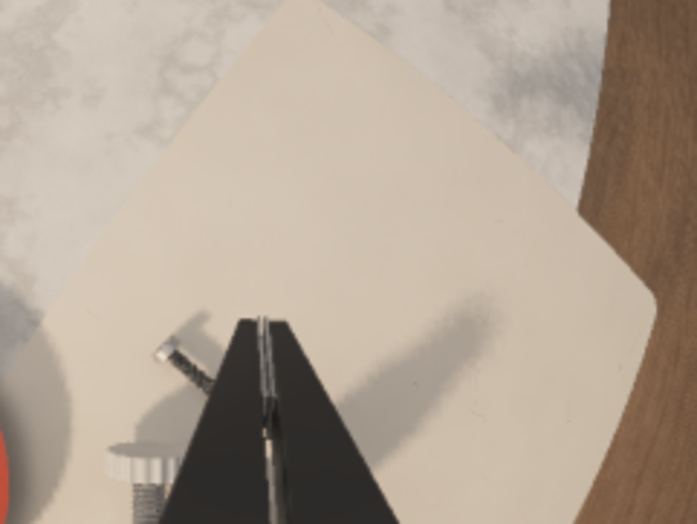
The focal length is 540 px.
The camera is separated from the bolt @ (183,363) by 233 millimetres.
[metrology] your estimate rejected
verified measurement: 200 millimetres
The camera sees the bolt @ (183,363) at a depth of 200 millimetres.
